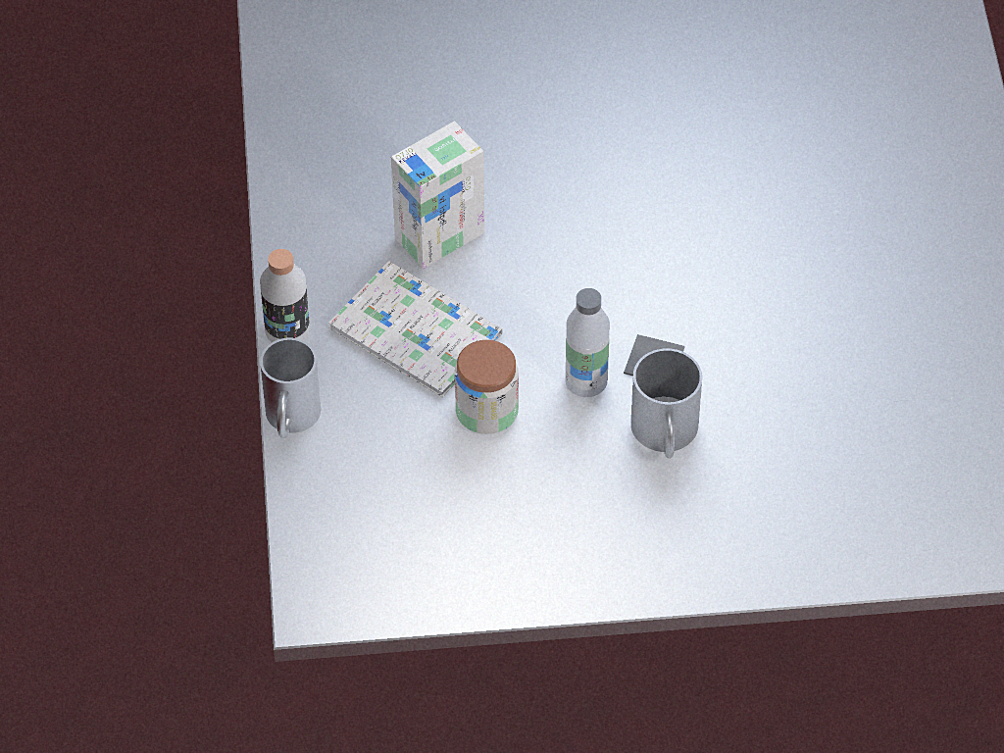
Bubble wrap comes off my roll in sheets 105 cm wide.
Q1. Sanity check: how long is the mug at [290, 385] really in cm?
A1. It comes to about 11 cm.

